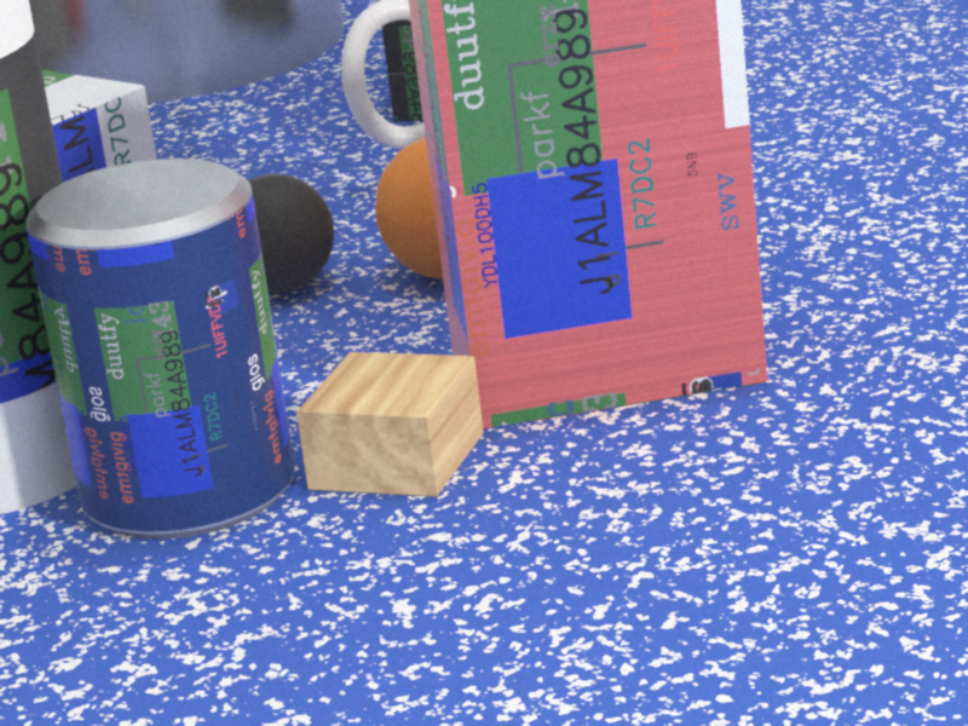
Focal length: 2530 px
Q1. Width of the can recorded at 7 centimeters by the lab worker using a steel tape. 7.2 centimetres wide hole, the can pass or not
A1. yes

